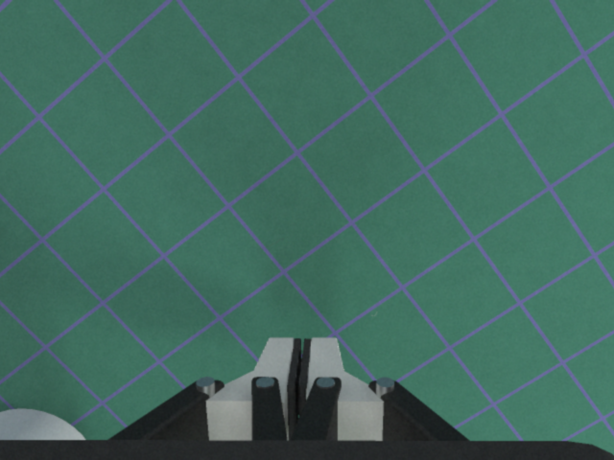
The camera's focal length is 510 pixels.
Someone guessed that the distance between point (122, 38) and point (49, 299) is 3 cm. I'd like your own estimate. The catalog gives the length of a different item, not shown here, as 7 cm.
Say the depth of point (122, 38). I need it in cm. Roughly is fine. 15
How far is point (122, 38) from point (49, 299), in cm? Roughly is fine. 9
